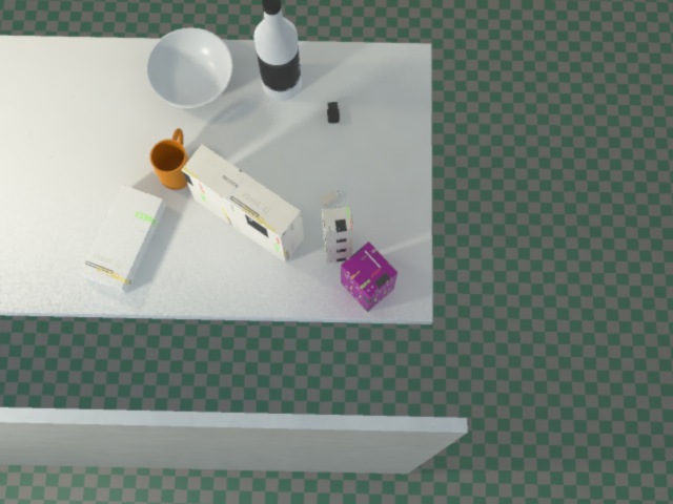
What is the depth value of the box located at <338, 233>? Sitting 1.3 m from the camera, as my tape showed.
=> 1.3 m
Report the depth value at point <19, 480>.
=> 2 m
